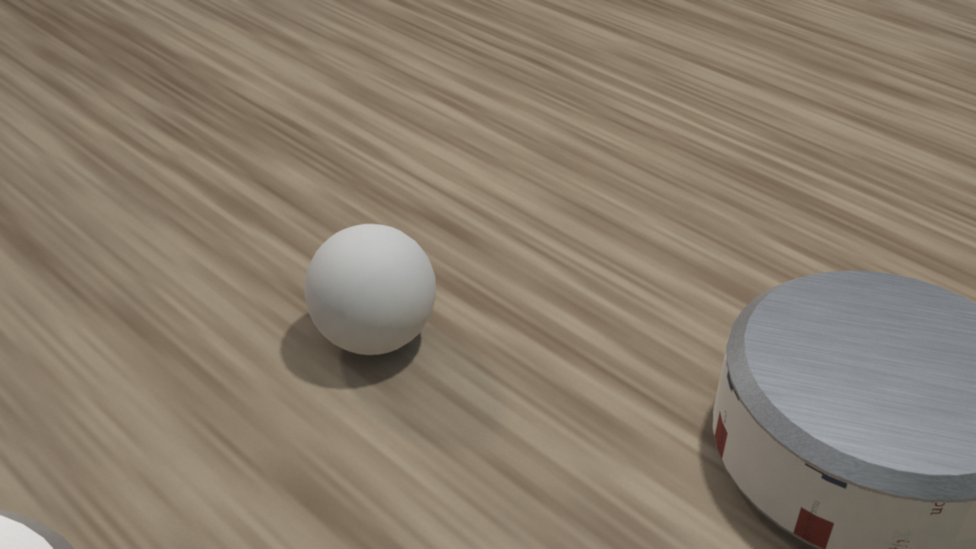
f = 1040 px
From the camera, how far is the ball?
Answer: Looks like 0.296 m.
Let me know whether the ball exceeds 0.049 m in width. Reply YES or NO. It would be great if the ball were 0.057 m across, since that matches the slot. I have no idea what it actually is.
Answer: NO
